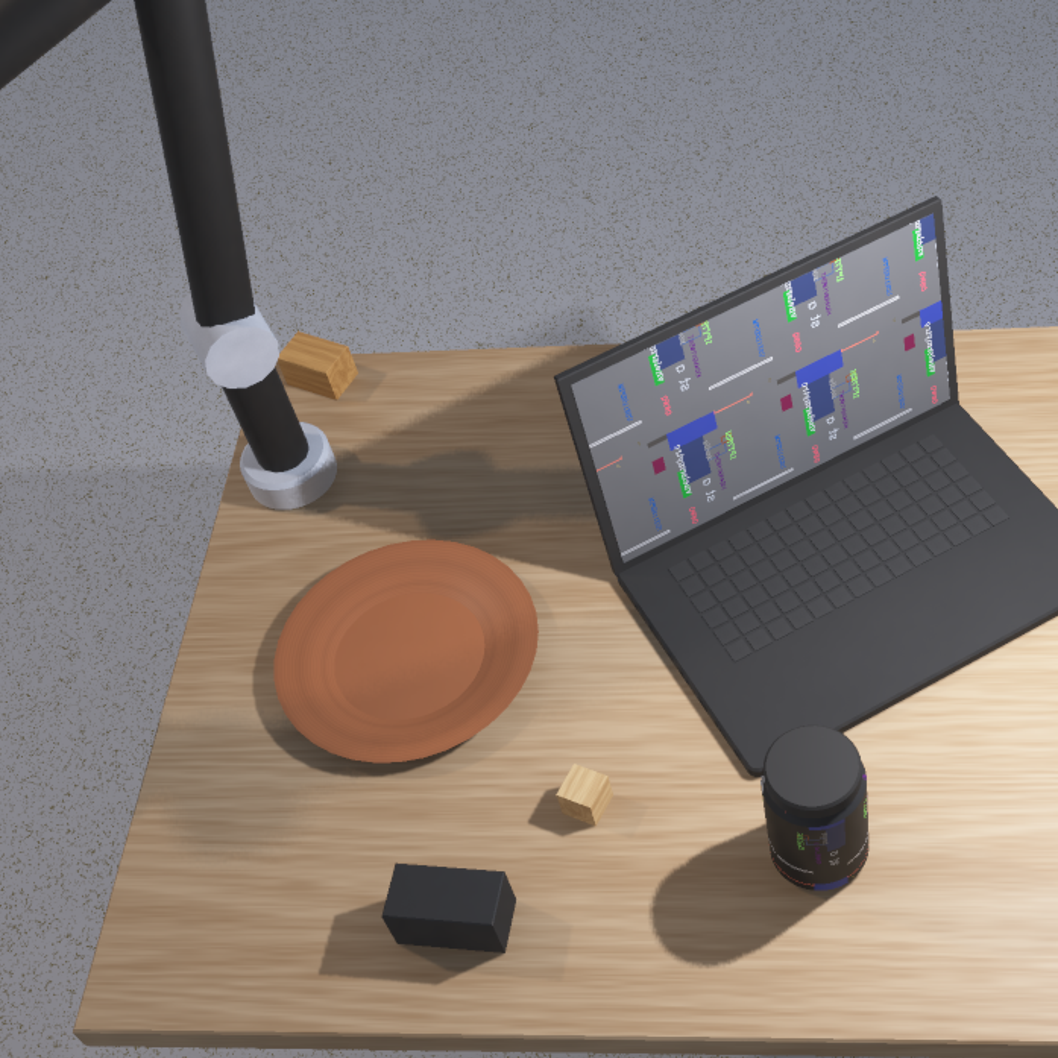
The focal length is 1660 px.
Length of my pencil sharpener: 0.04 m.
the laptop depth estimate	1.41 m
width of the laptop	0.34 m
